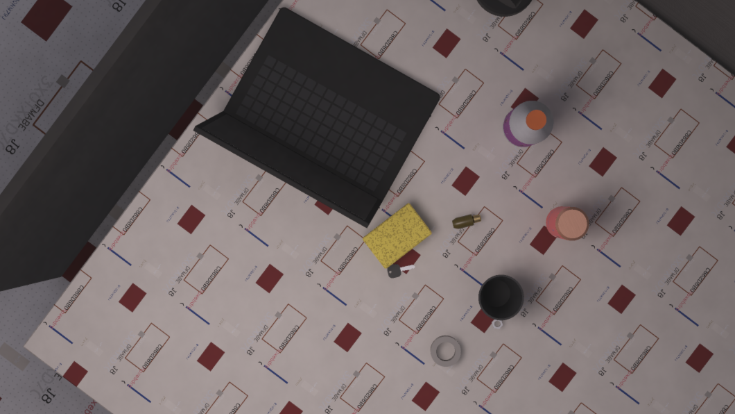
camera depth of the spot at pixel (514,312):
6.9 ft
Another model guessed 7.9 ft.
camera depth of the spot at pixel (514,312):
6.9 ft
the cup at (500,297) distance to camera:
7.1 ft
